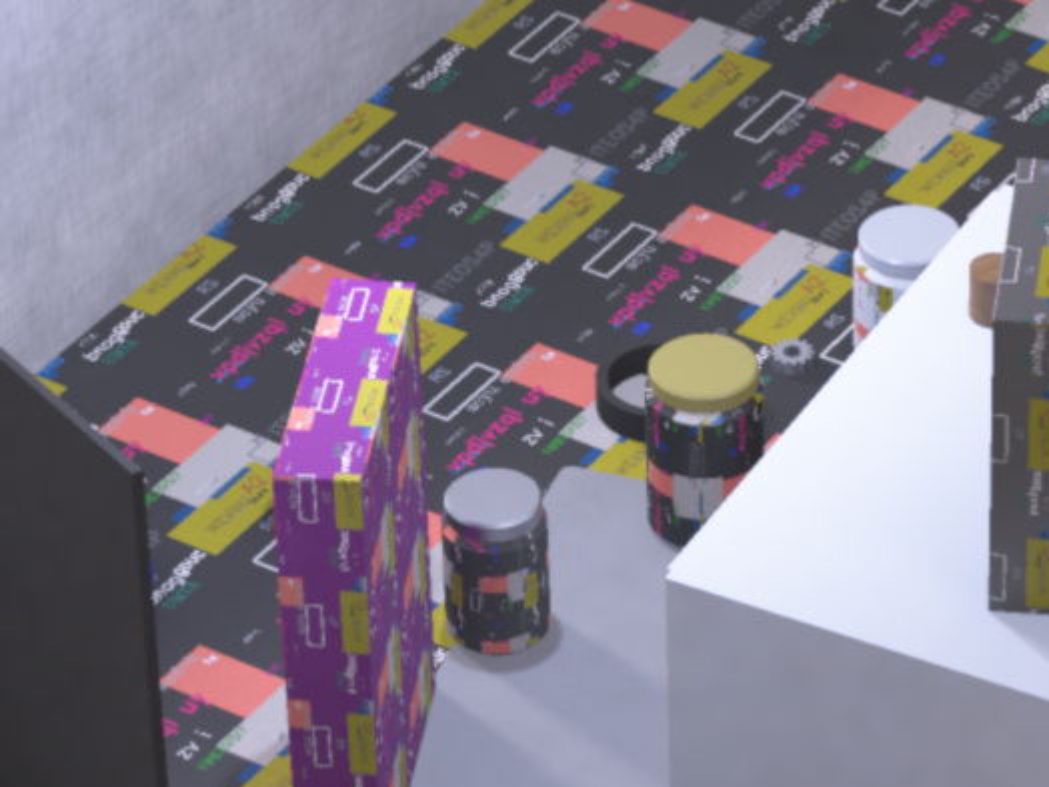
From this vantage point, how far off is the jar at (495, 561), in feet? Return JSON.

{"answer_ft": 14.6}

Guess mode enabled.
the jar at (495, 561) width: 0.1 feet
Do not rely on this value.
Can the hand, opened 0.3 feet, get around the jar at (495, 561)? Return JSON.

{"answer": true}

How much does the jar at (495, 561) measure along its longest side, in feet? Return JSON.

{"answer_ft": 0.4}

